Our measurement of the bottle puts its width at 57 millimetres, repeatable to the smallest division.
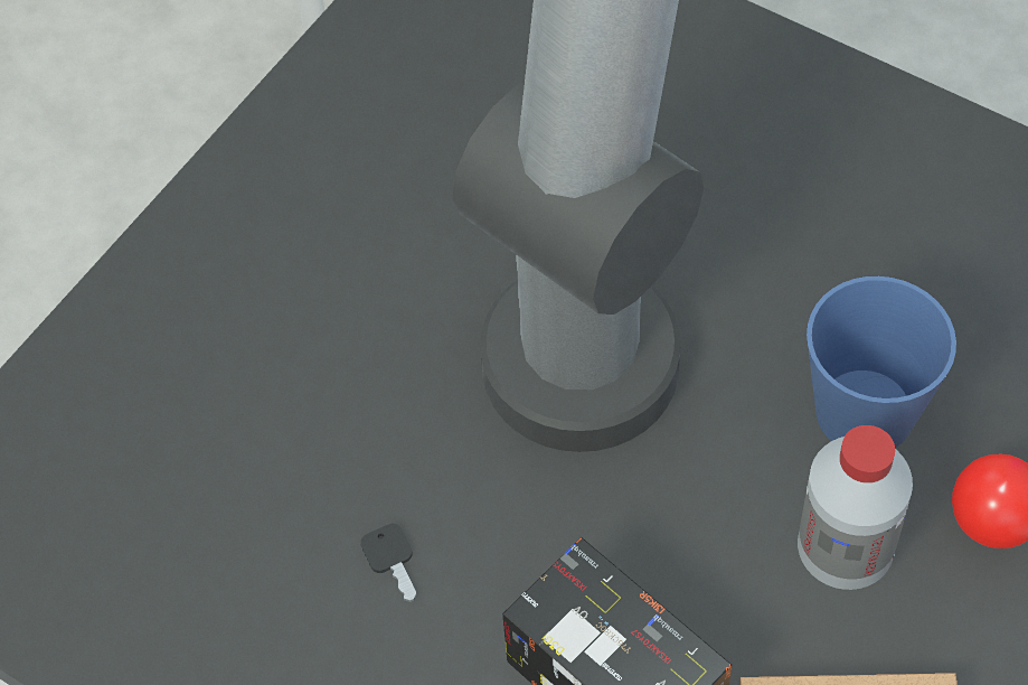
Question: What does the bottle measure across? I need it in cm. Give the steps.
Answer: Actual size ~ 5.7 cm (from the question)
Answer: 5.7 cm
